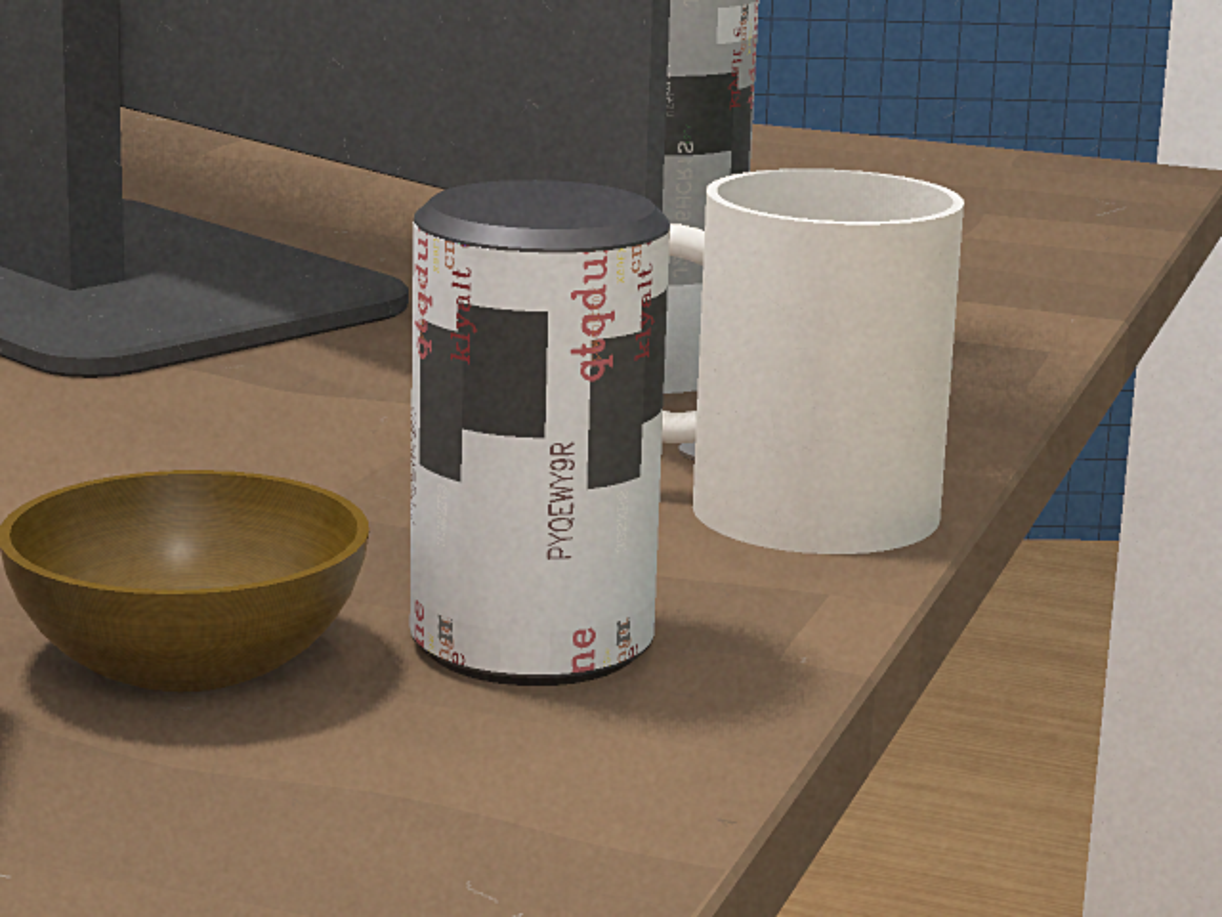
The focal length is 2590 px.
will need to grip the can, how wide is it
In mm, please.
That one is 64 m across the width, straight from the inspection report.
That 64 m doesn't fit this picture. I'd estimate 64 millimeters.
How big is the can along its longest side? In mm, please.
133 millimeters
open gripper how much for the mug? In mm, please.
76 millimeters
